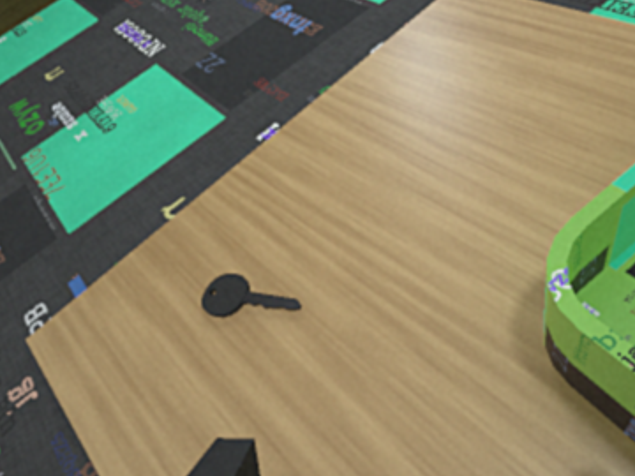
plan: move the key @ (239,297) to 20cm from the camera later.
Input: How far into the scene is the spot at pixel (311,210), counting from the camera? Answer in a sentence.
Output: In camera coordinates, the spot at pixel (311,210) has a depth of 25cm.
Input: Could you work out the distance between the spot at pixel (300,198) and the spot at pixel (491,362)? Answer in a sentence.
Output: The spot at pixel (300,198) and the spot at pixel (491,362) are 14cm apart.
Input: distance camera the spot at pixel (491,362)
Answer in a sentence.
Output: The z-distance from the camera to the spot at pixel (491,362) is 15.8cm.
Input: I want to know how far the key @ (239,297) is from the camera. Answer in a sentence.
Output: Seen from the camera, the key @ (239,297) lies at a depth of 22.7cm.
